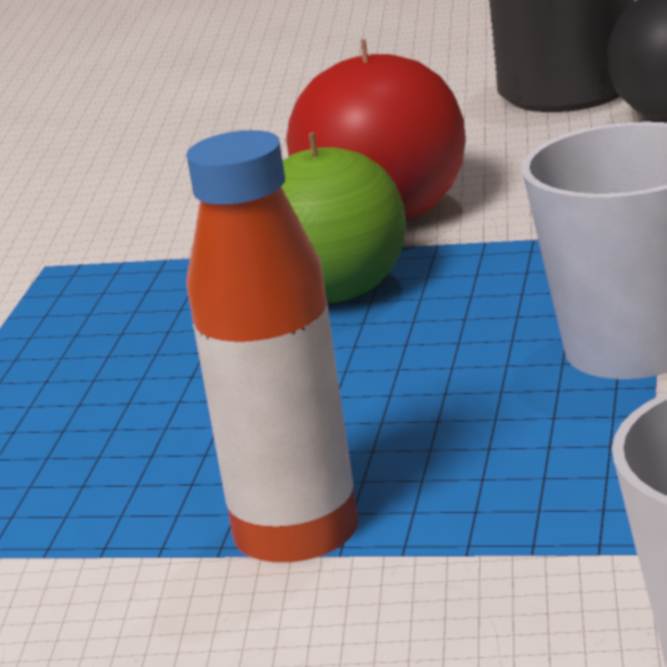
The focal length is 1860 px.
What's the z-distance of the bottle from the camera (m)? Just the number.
0.6
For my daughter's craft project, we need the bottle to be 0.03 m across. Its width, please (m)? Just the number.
0.04
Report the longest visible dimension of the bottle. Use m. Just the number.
0.15
